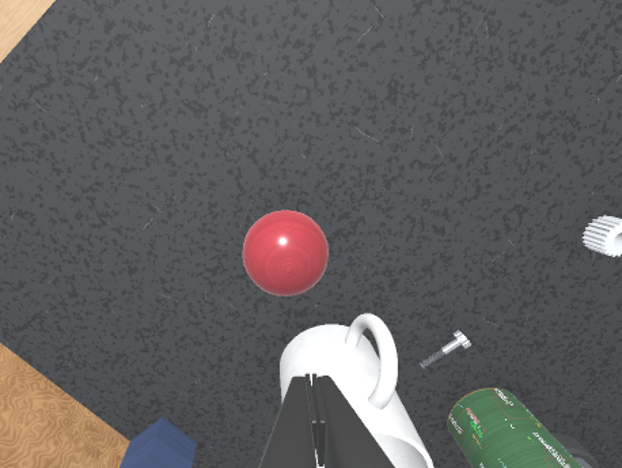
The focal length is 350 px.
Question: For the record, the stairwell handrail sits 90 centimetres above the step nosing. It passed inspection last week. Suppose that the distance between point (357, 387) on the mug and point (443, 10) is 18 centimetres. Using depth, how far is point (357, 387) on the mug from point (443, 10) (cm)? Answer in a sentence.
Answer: The vector from point (357, 387) on the mug to point (443, 10) has a length of 18 centimetres.

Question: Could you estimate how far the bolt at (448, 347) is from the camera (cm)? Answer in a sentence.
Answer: In camera coordinates, the bolt at (448, 347) has a depth of 22.5 centimetres.

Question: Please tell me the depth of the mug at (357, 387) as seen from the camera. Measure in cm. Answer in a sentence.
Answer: The z-distance from the camera to the mug at (357, 387) is 16.3 centimetres.

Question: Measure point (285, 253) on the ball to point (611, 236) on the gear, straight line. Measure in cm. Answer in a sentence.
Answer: The straight-line distance between point (285, 253) on the ball and point (611, 236) on the gear is 18.3 centimetres.

